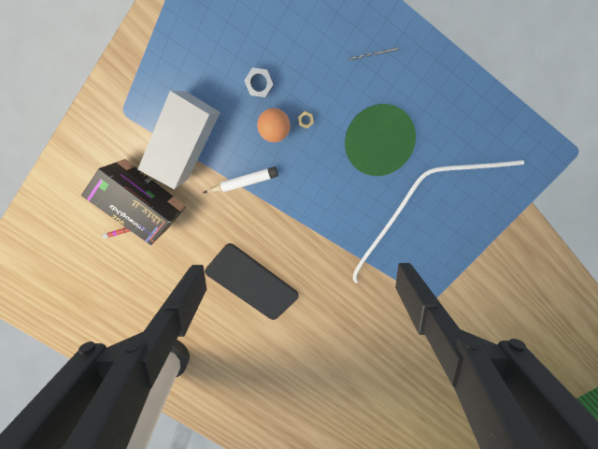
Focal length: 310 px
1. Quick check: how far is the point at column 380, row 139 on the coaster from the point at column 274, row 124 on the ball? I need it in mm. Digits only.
150
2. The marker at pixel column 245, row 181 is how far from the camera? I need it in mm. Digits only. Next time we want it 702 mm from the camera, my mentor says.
442
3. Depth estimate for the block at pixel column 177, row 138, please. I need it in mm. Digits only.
383
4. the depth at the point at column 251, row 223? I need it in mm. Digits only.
484
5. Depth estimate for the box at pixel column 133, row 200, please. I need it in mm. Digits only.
405
